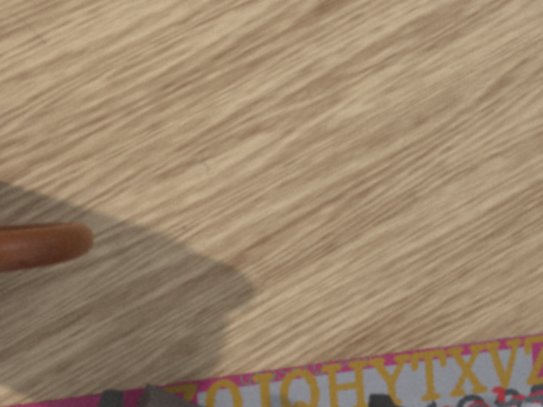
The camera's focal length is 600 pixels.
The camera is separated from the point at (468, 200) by 266 millimetres.
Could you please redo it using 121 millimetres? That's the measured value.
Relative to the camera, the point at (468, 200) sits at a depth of 121 millimetres.
